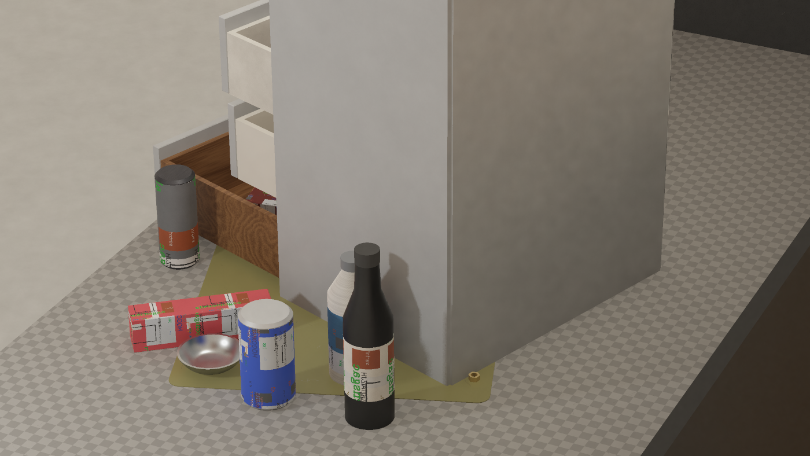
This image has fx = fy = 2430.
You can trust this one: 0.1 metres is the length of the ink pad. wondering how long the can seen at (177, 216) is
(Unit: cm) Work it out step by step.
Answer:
Distance from the camera ≈ 320.7 cm
Edge pixels: (174, 164), (180, 269)
Size in the image = √((180 - 174)² + (269 - 164)²) = 105 px
Actual size = distance from the camera · size in the image / focal length = 320.7 · 105 / 2430 = 13.9 cm
